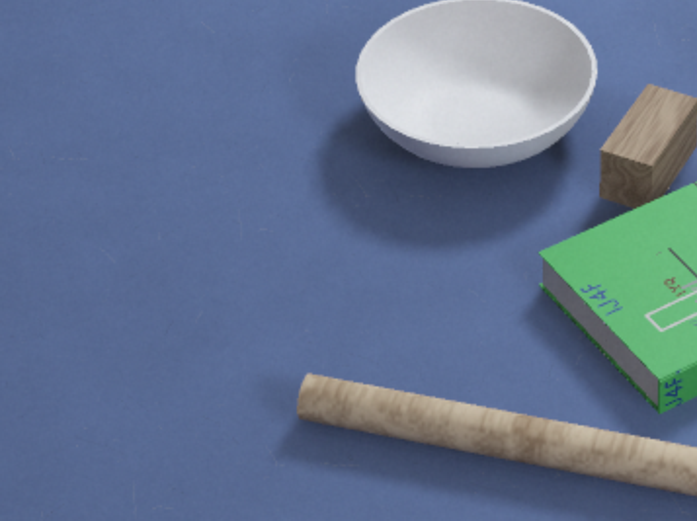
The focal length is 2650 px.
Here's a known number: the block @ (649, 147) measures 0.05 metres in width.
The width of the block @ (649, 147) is 0.05 metres.
